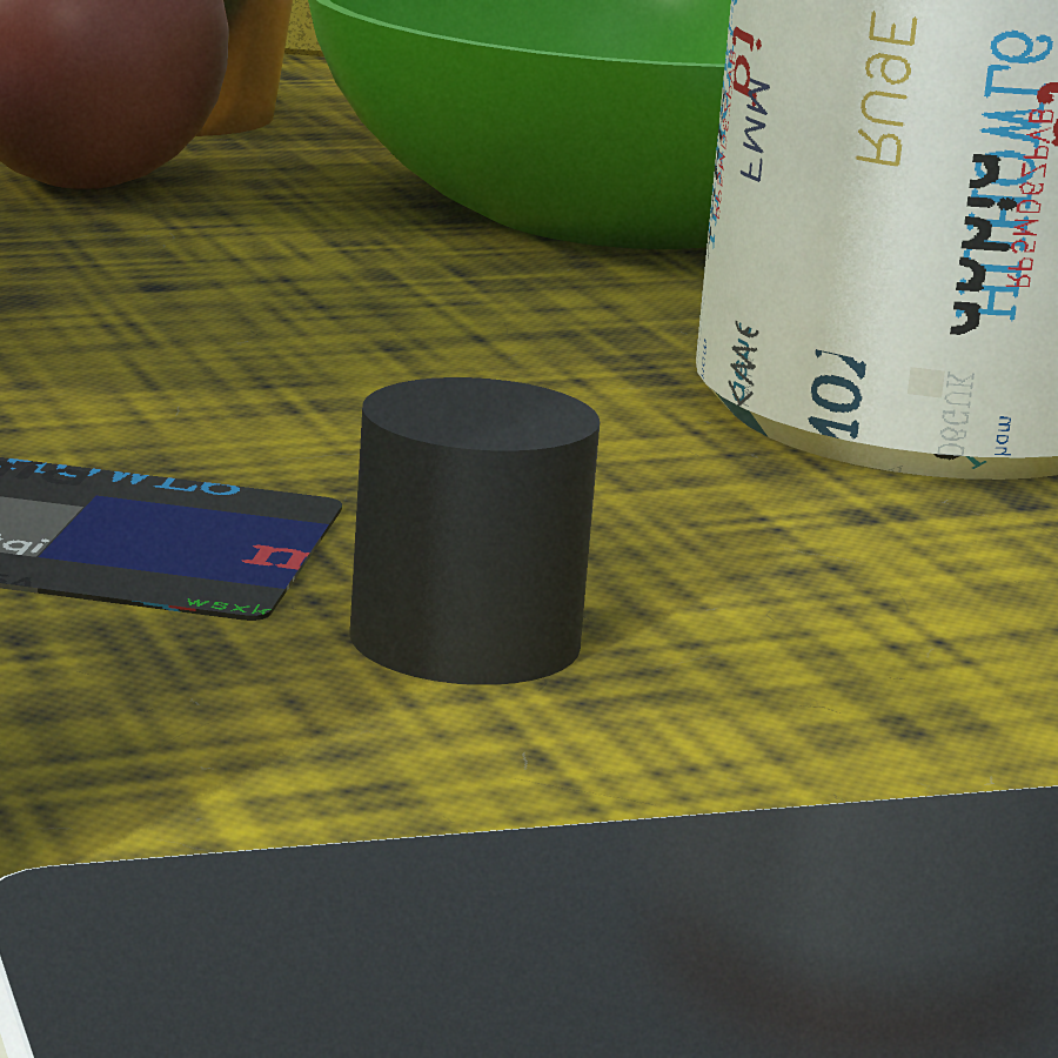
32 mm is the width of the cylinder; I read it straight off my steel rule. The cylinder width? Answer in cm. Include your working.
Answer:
Real size ≈ 3.2 cm, as given
There's nothing to calculate: the width is 3.2 cm.
